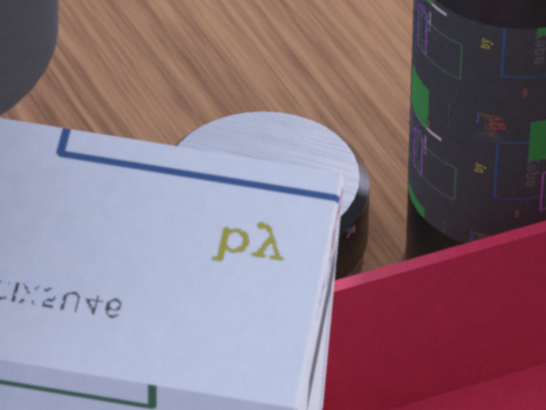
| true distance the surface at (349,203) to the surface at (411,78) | 6.5 cm |
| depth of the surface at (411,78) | 107.6 cm |
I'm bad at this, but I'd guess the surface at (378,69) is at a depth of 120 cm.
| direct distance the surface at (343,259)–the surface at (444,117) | 9.1 cm |
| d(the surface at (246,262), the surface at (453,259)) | 44.5 cm |
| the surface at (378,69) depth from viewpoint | 122.6 cm |
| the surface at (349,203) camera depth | 111.4 cm |
